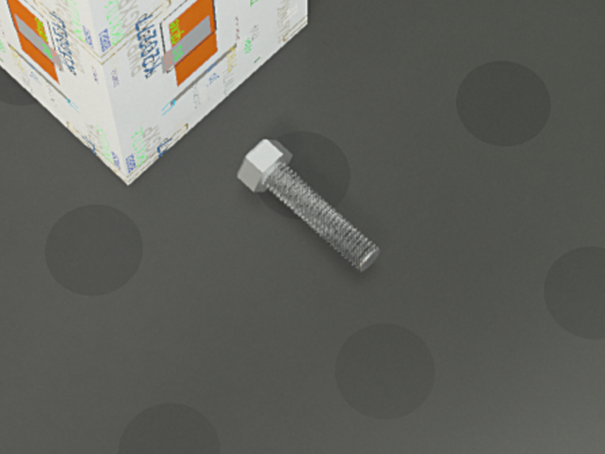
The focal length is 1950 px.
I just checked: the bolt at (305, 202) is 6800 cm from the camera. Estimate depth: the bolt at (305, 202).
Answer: That 6800 cm doesn't fit this picture. I'd estimate 49.6 cm.
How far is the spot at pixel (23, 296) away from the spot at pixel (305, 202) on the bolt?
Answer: About 7.5 cm.
